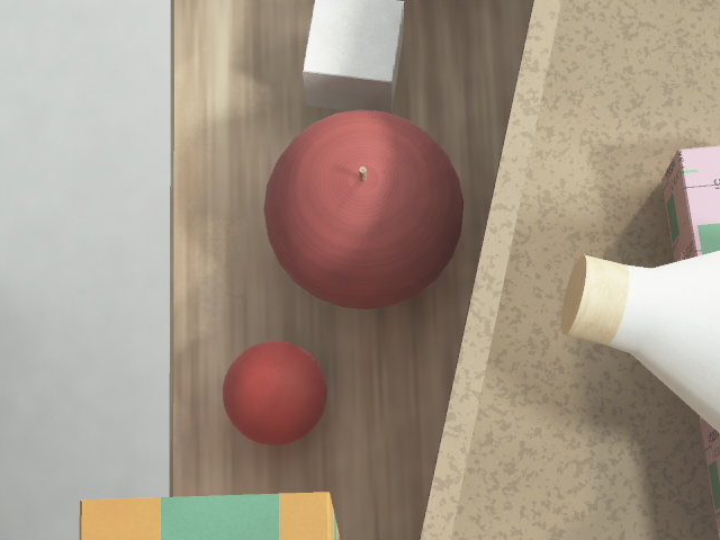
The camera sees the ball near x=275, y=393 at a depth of 582mm.
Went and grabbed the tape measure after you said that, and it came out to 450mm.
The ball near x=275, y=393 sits 450mm from the camera.
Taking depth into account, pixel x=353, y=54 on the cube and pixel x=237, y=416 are 125mm apart.
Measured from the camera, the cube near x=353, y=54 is 485mm away.
